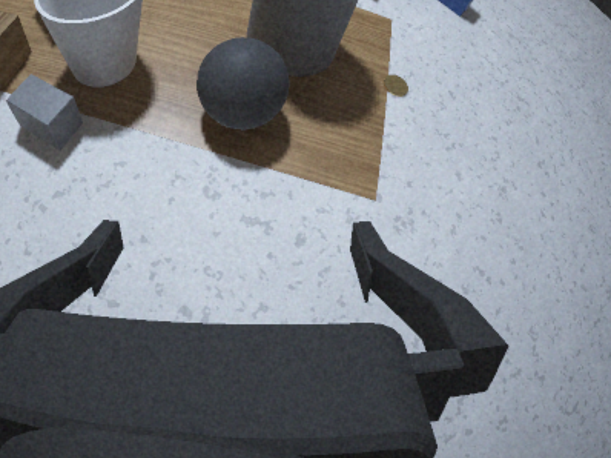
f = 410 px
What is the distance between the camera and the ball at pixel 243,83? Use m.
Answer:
0.247 m
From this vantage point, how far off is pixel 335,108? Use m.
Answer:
0.332 m
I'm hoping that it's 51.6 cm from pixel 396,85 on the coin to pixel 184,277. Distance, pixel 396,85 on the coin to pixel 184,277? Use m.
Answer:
0.251 m
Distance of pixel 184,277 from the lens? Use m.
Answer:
0.256 m
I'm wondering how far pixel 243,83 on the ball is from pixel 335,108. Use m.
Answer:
0.107 m
